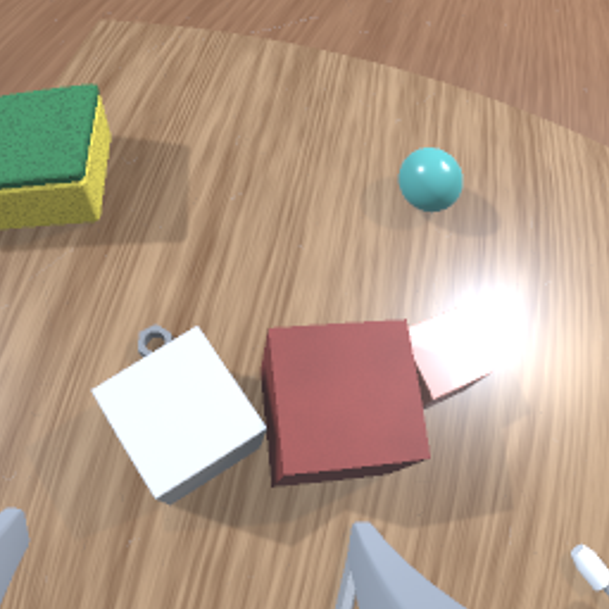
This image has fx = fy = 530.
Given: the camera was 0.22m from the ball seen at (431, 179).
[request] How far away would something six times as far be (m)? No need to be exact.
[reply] 1.32
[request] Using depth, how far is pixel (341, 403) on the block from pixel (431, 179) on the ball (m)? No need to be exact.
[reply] 0.11
